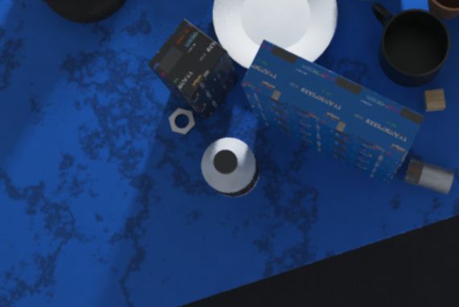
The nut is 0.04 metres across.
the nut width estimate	0.04 metres
